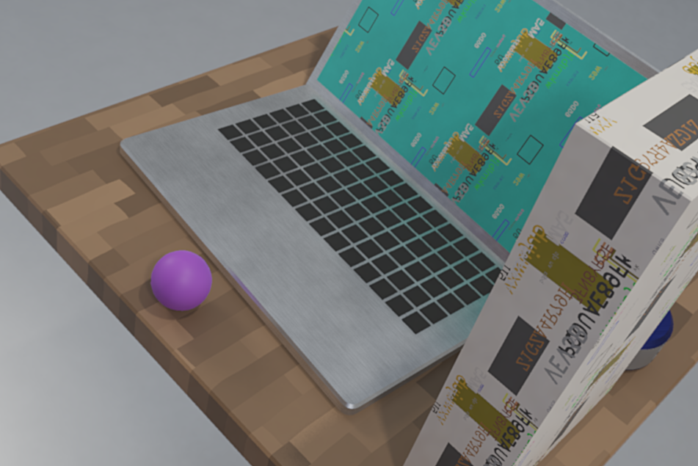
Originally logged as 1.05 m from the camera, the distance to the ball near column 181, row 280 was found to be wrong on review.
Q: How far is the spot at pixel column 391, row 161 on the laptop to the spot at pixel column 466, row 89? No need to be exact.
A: That's roughly 0.1 m.
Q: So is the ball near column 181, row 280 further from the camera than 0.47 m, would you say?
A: yes
